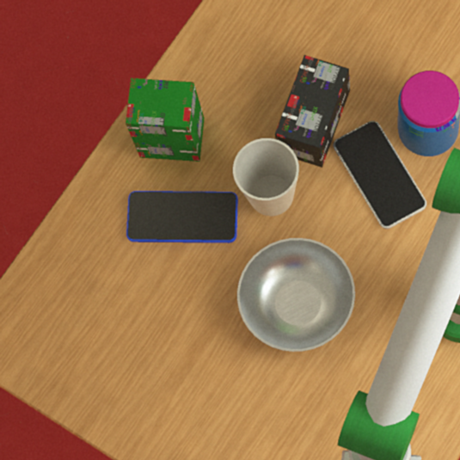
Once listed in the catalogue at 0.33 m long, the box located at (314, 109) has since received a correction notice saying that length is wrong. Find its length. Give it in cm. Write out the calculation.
Depth ≈ 231.1 cm
Opposite edges: (296, 156), (330, 63)
Size in pixels = sqrt((330 - 296)^2 + (156 - 63)^2) = 99 px
Focal length ≈ 1670 px
Physical size = depth * size in pixels / focal length = 231.1 * 99 / 1670 = 13.7 cm
